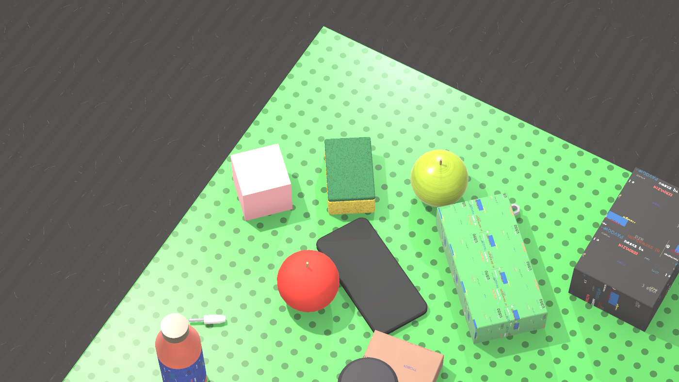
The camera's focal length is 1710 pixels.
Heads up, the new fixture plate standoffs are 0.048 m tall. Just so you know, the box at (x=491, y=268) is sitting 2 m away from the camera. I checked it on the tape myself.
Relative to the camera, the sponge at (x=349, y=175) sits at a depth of 2.07 m.
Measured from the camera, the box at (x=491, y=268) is 2 m away.
